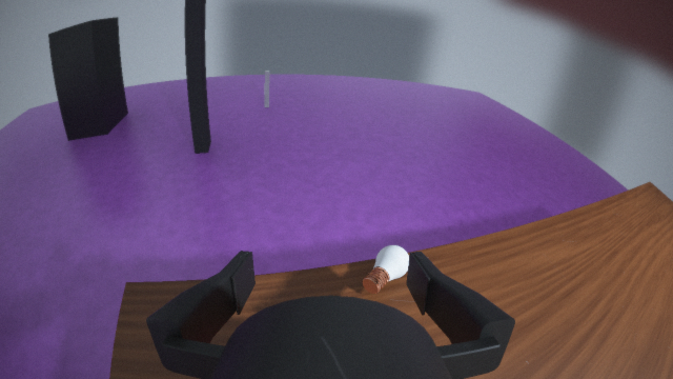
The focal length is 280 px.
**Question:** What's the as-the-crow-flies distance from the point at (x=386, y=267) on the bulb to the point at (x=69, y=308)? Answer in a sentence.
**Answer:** They're about 1.314 meters apart.

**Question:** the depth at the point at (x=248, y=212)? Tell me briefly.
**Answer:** Around 1.37 meters.

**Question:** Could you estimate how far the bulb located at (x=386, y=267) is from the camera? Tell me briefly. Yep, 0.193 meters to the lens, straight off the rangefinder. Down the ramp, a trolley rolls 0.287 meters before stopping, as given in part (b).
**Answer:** According to the information above, 0.193 meters.

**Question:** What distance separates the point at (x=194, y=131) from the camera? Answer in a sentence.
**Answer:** That's 1.775 meters.

